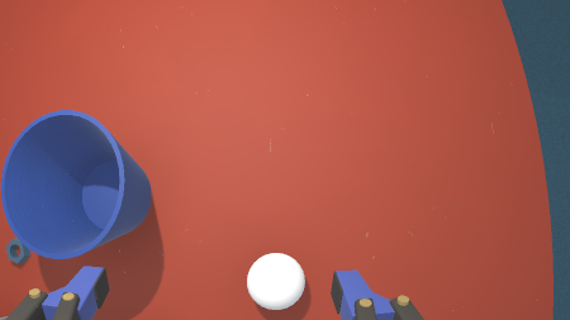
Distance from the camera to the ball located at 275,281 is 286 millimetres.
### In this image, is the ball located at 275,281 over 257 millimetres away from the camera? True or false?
True.

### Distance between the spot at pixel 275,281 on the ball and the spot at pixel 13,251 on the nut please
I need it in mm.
276

